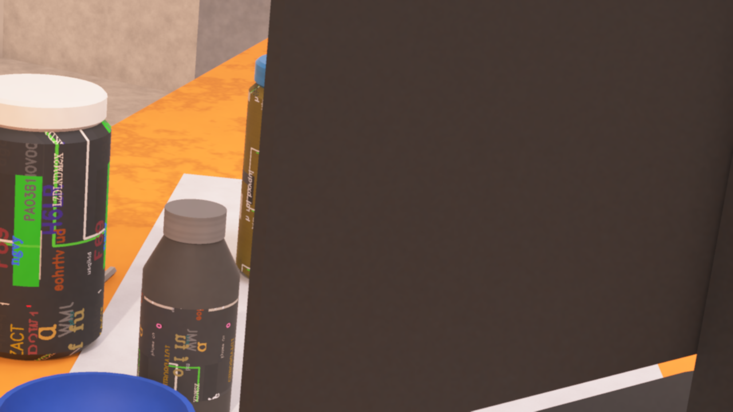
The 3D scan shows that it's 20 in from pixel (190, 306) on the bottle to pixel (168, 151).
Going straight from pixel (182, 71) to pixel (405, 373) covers 173 in.
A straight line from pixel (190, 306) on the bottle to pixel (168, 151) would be 20 in long.
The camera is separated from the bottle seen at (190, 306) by 26 in.
